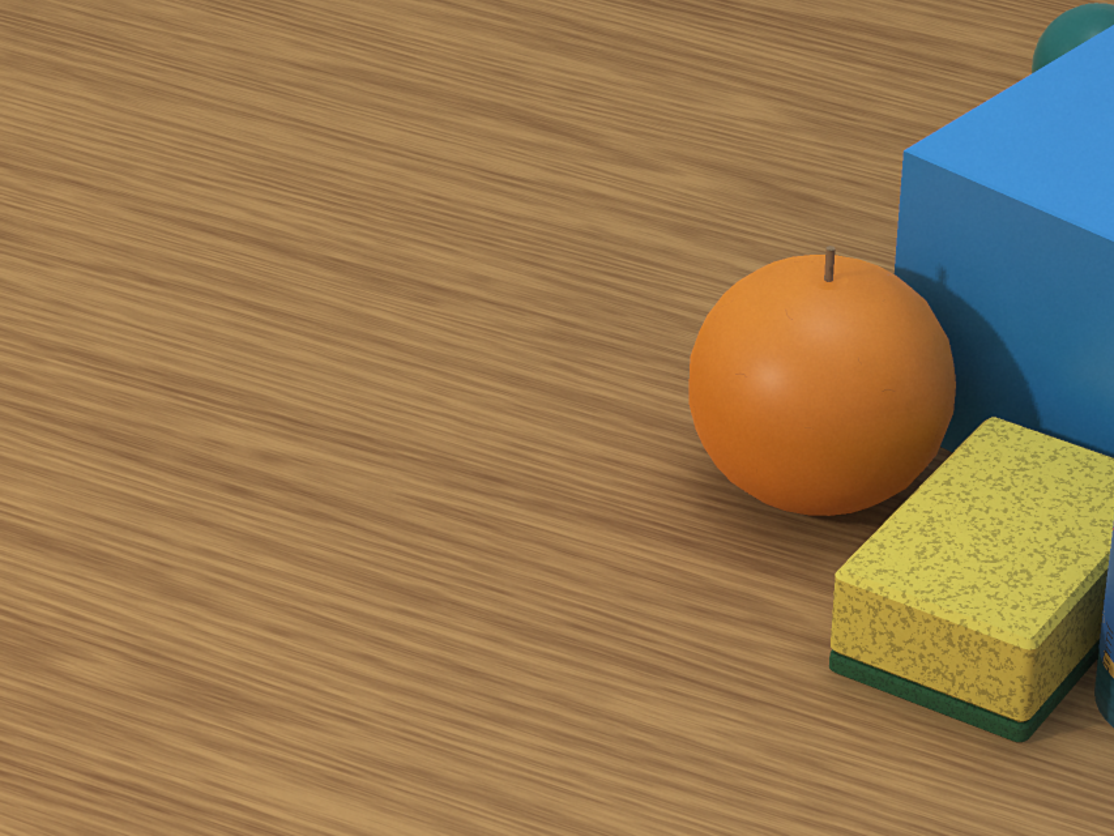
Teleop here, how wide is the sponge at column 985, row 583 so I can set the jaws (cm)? Roughly 6.4 centimeters
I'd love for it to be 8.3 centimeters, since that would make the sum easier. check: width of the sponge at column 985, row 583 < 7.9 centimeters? Yes
